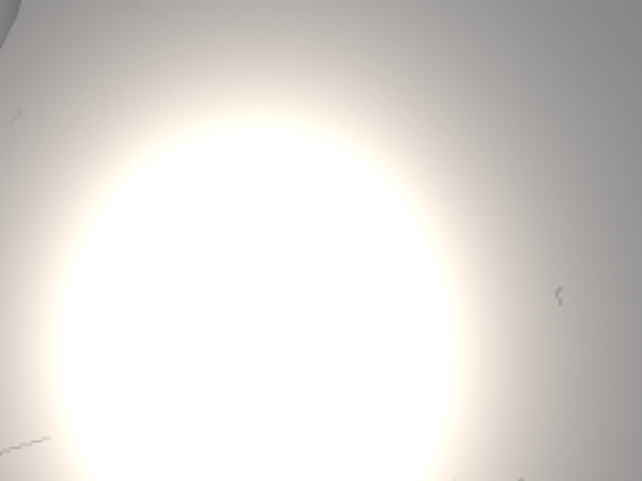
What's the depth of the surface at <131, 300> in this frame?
Approximately 12.9 centimetres
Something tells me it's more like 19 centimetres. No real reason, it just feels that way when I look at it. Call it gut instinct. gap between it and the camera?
Approximately 12.9 centimetres
